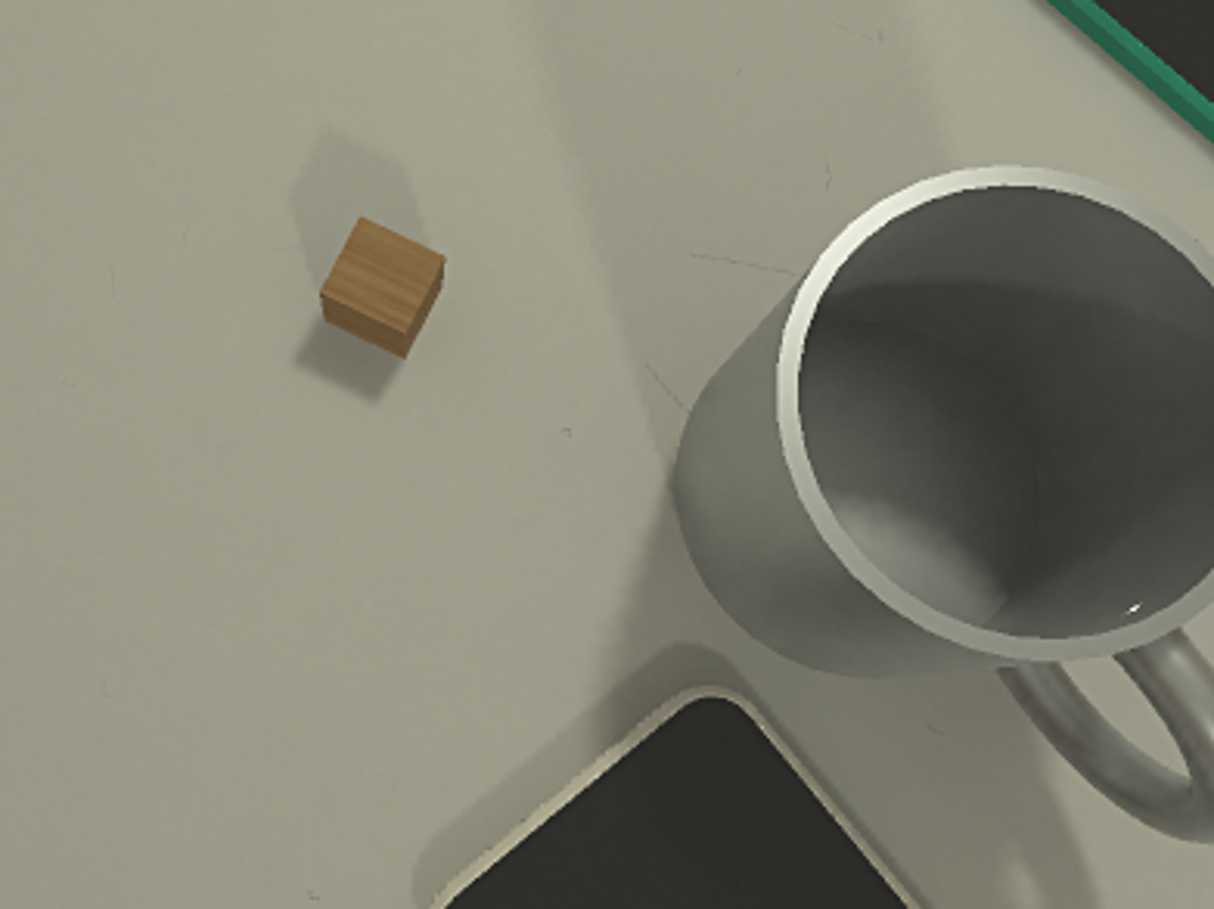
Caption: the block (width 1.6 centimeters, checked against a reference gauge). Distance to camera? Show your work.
Actual size ≈ 1.6 cm (from the question)
Endpoints: (337, 264), (426, 309)
Size in the image = √((426 - 337)² + (309 - 264)²) = 100 px
Focal length ≈ 1480 px
Depth = focal length × actual size / size in the image = 1480 × 1.6 / 100 = 23.7 cm
